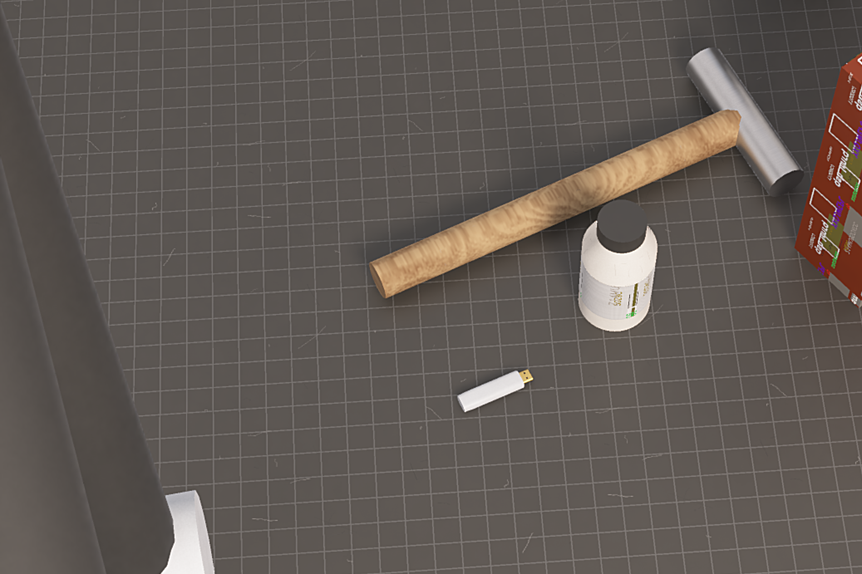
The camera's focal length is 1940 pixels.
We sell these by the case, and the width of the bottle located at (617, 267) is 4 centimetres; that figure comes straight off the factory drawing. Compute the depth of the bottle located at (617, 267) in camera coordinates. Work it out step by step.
Real span ≈ 4.0 cm, as given
Edge pixels: (581, 261), (654, 269)
Span in pixels = √((654 - 581)² + (269 - 261)²) = 73 px
Depth = focal length × real span / span in pixels = 1940 × 4.0 / 73 = 106.3 cm
